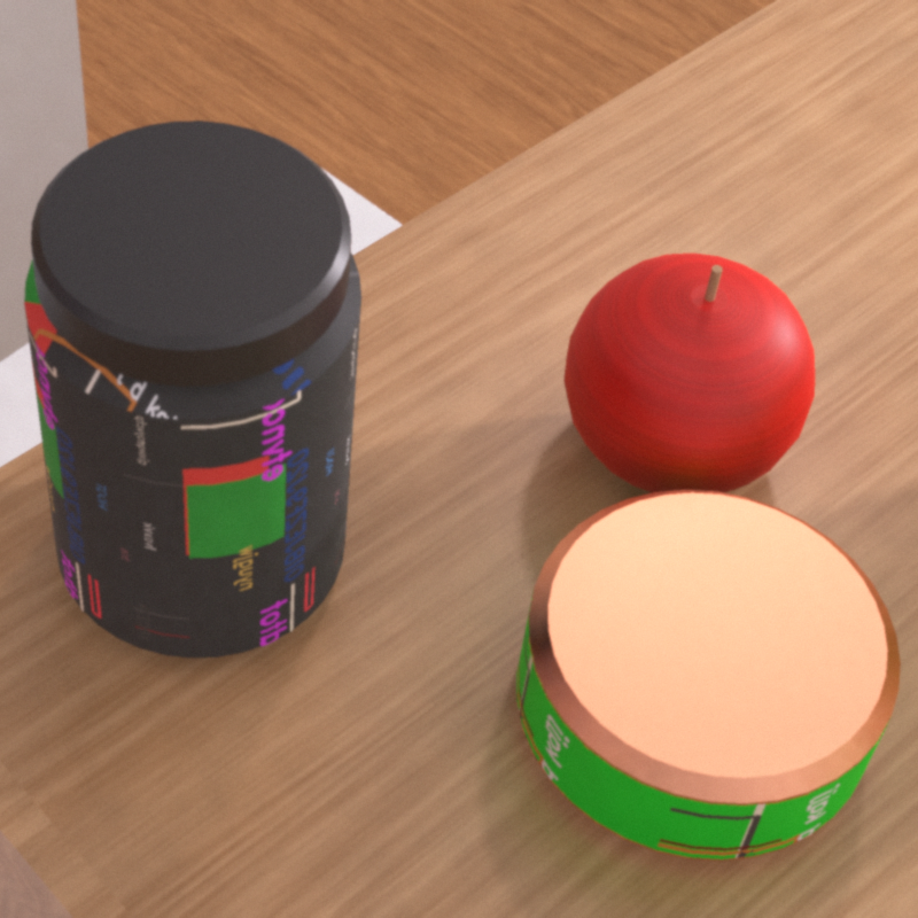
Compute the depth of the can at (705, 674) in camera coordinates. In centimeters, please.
~44.5 cm
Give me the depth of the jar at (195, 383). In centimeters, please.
~40.2 cm
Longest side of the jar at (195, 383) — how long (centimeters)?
~12.8 cm
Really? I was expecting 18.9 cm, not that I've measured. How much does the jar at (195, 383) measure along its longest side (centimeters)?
~12.8 cm
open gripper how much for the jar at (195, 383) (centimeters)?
~6.9 cm
